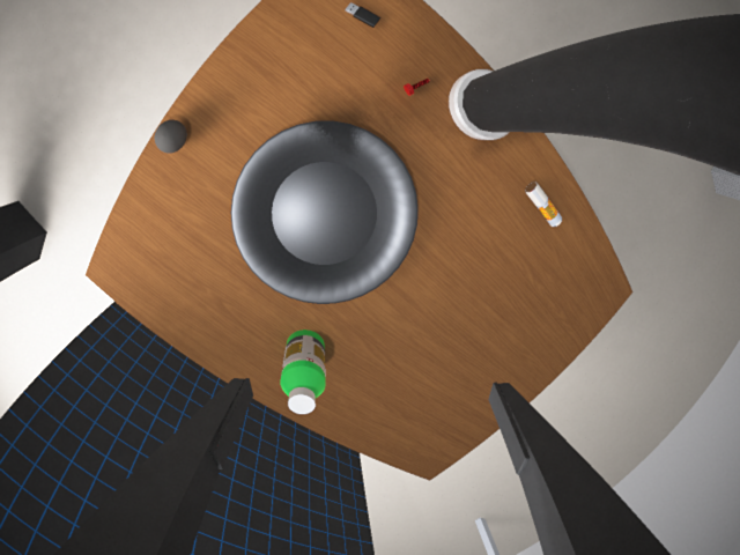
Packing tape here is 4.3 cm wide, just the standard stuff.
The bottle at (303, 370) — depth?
Around 36.3 cm.
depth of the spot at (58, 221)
Around 94.3 cm.
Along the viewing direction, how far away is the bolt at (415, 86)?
Around 33.4 cm.
